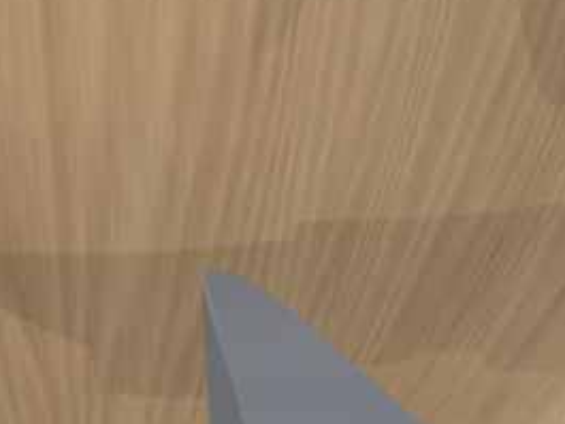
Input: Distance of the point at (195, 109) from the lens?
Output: approx. 11.8 cm
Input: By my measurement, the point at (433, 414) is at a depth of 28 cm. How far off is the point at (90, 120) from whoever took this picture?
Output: approx. 10.1 cm
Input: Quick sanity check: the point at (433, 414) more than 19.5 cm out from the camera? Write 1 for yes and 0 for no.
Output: 1
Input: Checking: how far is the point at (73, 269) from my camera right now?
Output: approx. 12.3 cm
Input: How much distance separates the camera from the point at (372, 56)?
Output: approx. 11.9 cm
